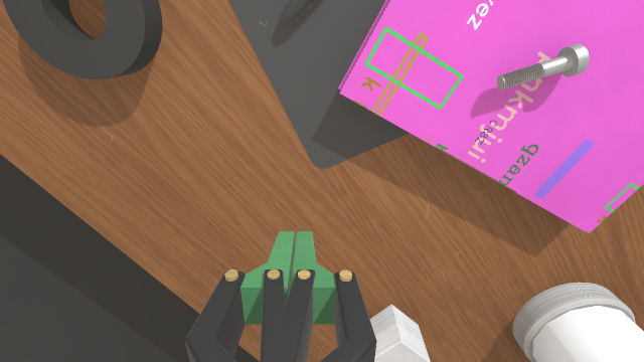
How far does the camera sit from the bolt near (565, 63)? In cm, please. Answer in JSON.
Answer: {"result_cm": 15.4}
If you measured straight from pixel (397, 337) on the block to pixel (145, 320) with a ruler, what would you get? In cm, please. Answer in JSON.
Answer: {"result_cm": 46.4}
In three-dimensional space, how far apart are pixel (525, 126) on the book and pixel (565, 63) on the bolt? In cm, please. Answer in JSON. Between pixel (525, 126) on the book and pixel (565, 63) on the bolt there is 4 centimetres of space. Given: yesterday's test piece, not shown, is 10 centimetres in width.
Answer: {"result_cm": 4}
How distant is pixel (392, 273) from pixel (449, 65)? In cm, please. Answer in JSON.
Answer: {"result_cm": 17.8}
